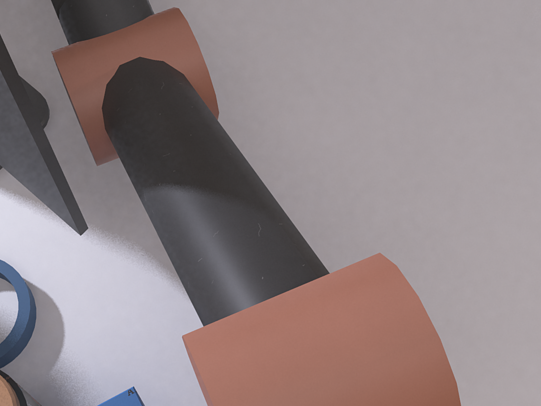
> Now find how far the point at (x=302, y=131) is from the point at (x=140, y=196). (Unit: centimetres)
~33.8 cm.
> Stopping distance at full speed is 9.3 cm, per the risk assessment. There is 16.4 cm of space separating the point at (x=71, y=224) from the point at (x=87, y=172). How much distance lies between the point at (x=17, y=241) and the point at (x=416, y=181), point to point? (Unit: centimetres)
~35.6 cm.
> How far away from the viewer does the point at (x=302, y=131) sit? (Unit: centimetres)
~88.6 cm.
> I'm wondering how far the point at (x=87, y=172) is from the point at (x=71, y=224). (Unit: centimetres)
16.4 cm.
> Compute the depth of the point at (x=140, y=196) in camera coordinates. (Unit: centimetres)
~56.4 cm.
